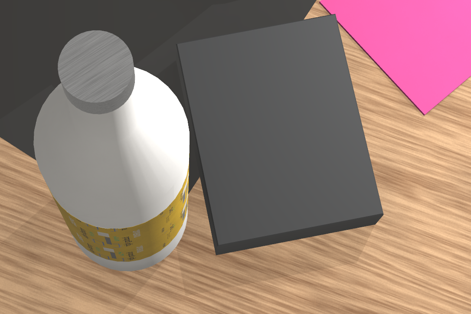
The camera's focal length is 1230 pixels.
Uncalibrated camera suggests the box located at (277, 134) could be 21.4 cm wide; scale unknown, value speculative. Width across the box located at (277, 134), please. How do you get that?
Distance from the camera ≈ 75.2 cm
Opposite edges: (194, 150), (360, 116)
Size in pixels = √((360 - 194)² + (150 - 116)²) = 169 px
Physical size = distance from the camera · size in pixels / focal length = 75.2 · 169 / 1230 = 10.3 cm
